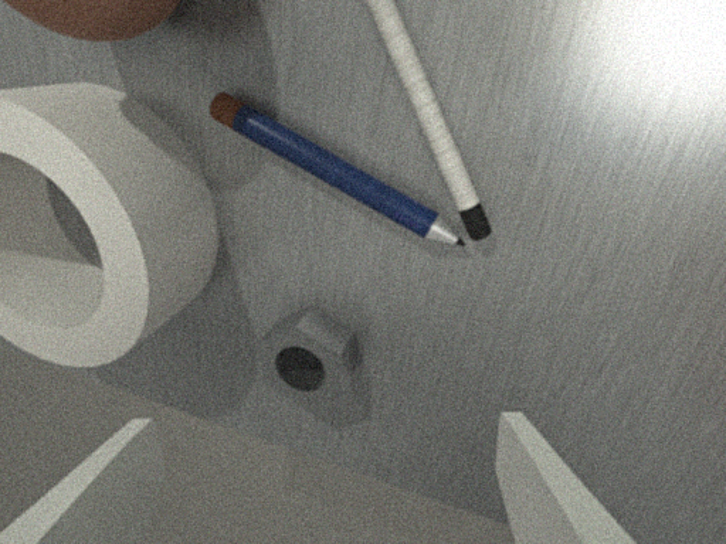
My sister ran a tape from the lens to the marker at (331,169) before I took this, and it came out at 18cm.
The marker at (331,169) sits 18cm from the camera.
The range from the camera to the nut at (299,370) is 23cm.
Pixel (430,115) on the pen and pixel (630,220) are 8cm apart.
